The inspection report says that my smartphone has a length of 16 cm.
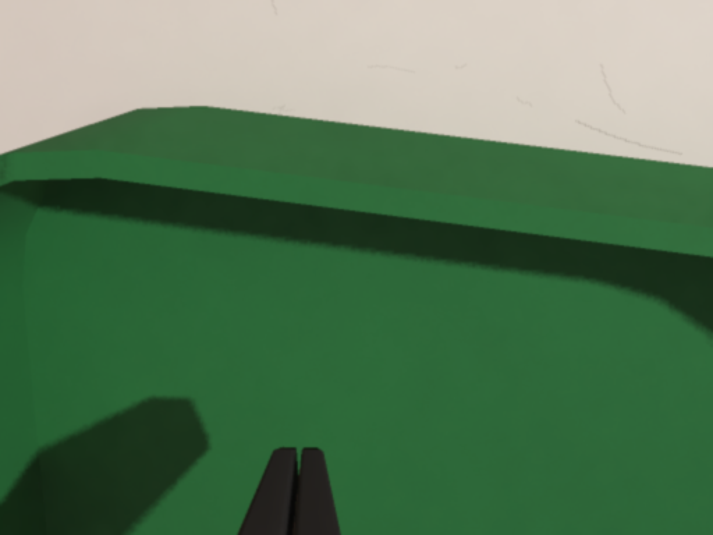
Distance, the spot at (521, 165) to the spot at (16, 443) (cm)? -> about 12.6 cm
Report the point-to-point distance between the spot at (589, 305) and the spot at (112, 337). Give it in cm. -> about 10.2 cm
